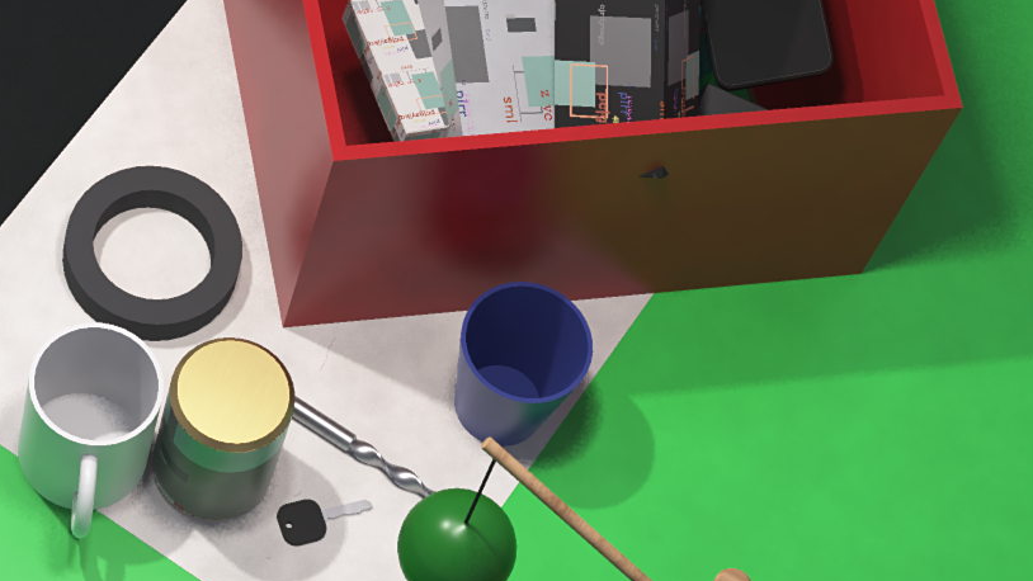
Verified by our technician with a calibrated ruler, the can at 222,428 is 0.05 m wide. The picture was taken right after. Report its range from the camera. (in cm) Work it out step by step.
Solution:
Physical span ≈ 5.0 cm (your figure)
Edges: (162, 413), (281, 443)
Span in the image = sqrt((281 - 162)^2 + (443 - 413)^2) = 123 px
Focal length ≈ 3700 px
Depth = focal length * physical span / span in the image = 3700 * 5.0 / 123 = 150.4 cm
